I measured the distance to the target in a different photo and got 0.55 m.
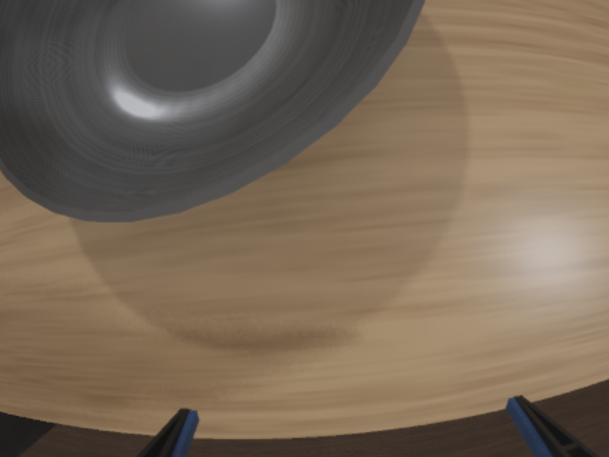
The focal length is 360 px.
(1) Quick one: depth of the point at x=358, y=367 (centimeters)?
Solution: 14 cm
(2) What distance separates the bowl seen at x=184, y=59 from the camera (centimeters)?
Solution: 13.5 cm
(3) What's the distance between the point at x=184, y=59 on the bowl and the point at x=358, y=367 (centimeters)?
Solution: 14.8 cm
